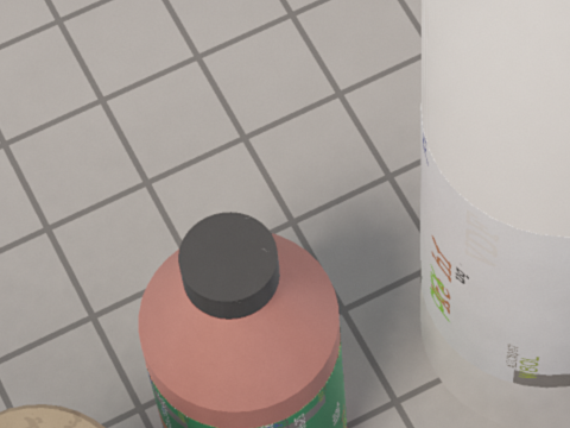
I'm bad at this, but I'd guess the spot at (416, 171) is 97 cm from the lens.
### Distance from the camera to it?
83.9 cm

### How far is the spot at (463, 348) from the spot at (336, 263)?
8.7 cm

